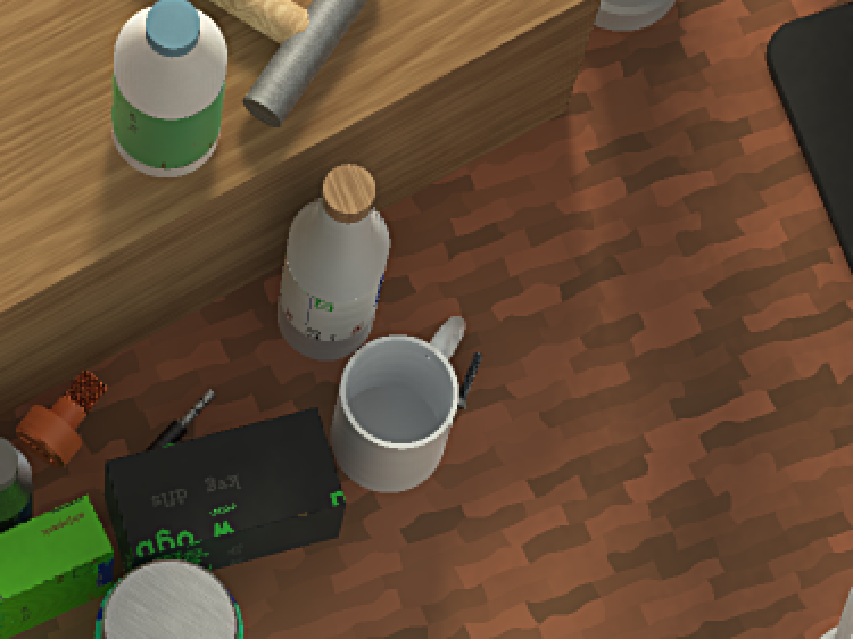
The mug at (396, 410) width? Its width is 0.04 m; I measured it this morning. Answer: 0.04 m.
